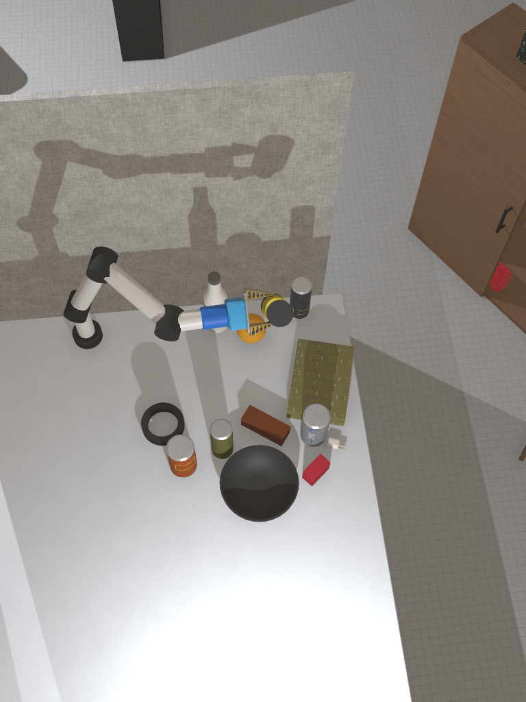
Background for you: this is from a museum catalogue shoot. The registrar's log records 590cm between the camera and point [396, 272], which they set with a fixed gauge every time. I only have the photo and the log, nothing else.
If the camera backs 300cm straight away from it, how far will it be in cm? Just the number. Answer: 890
